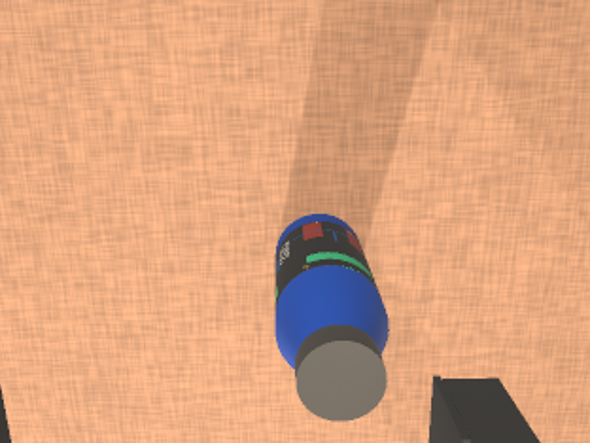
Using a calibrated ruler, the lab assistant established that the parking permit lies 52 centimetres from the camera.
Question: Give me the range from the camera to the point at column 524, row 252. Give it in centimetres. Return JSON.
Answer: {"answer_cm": 35.5}

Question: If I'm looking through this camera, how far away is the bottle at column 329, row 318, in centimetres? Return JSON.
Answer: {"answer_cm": 23.6}

